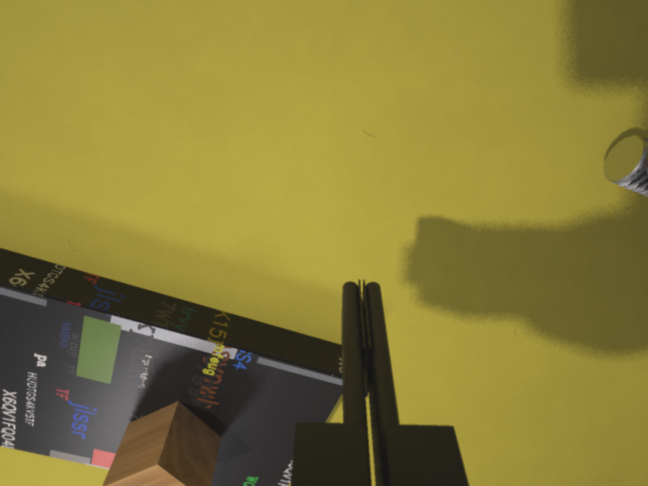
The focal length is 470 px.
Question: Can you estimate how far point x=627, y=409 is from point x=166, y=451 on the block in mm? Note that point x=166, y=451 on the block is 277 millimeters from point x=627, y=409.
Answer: 277 millimeters

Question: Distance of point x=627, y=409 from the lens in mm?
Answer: ~297 millimeters

